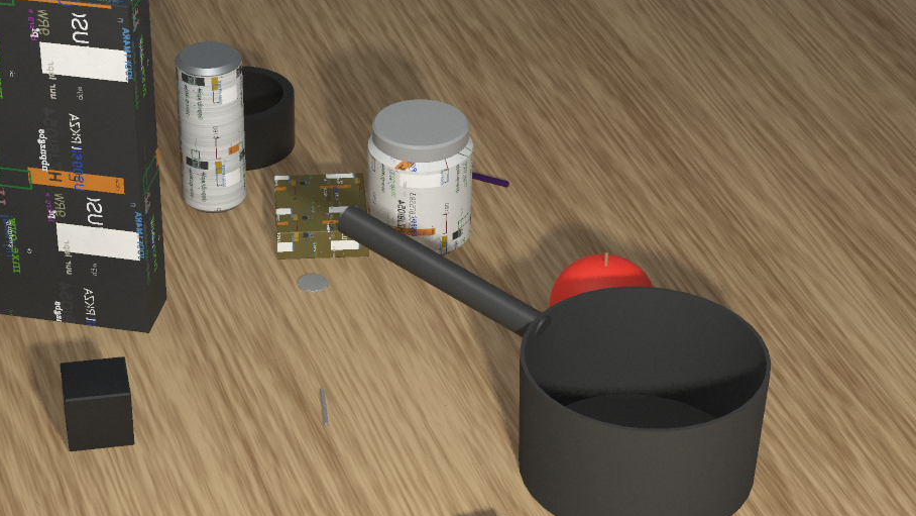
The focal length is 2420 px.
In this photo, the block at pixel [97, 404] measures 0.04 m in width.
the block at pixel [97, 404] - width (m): 0.04
